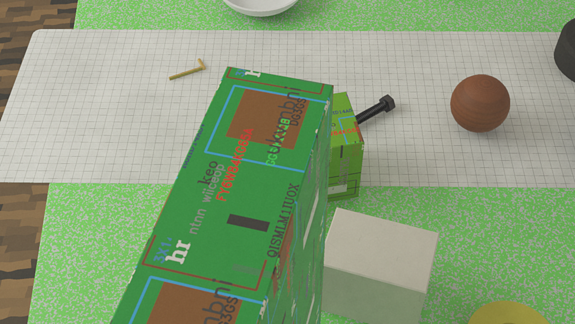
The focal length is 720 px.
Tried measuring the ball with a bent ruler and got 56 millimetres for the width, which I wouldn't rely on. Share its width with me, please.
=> ~55 millimetres
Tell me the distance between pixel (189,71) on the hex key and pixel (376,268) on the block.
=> ~338 millimetres
